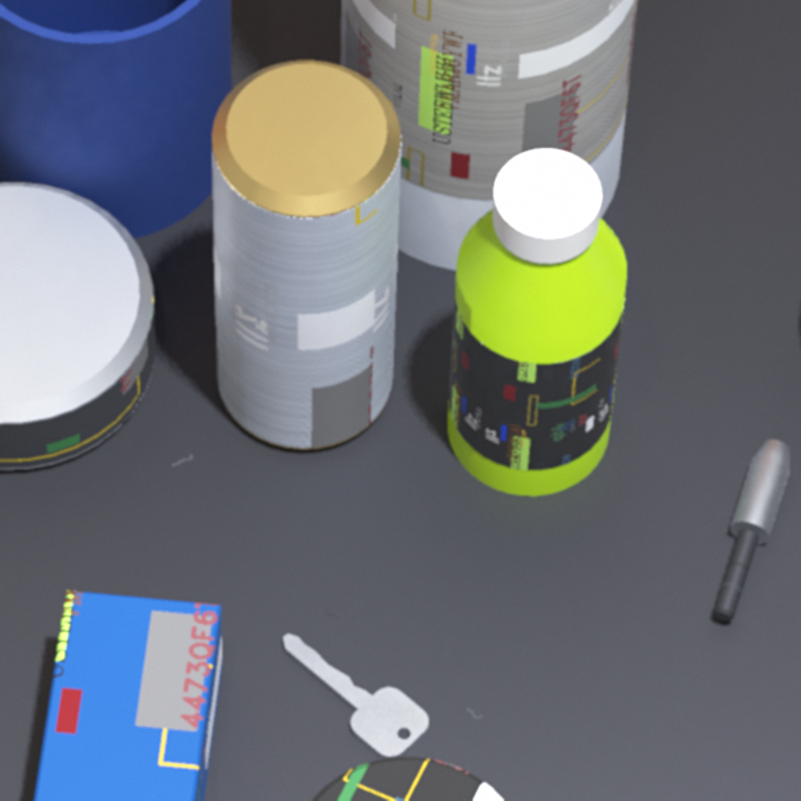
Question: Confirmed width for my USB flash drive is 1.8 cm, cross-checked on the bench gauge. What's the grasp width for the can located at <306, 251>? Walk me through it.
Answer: Distance from the camera ≈ 139.1 cm
Edges: (215, 254), (397, 254)
Apparent size = 397 - 215 = 182 px
Focal length ≈ 4850 px
True size = distance from the camera × apparent size / focal length = 139.1 × 182 / 4850 = 5.2 cm
